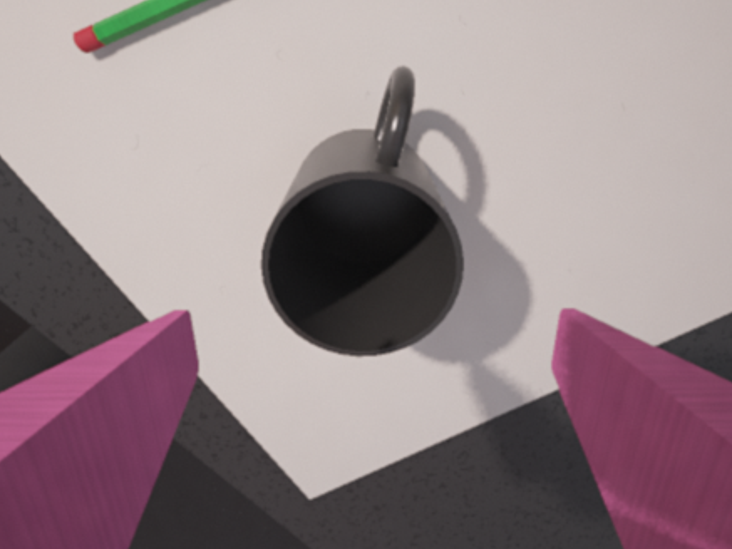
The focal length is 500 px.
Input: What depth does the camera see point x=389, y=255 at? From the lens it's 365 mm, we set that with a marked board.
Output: 365 mm.
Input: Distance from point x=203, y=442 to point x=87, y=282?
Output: 170 mm.
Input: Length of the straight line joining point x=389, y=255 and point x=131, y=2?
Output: 222 mm.
